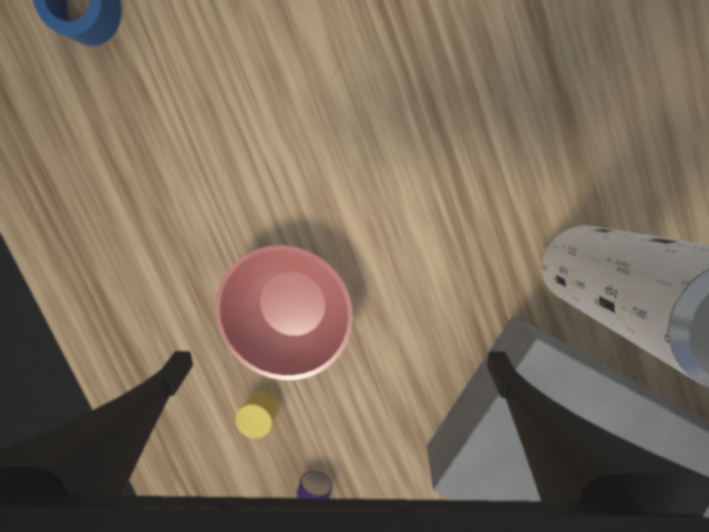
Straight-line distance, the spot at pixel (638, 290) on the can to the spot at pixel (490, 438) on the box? About 13.4 centimeters
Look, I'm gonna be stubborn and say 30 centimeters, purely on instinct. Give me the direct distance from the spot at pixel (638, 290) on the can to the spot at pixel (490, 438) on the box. About 13.4 centimeters
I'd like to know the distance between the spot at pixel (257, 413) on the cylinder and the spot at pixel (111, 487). About 19.8 centimeters
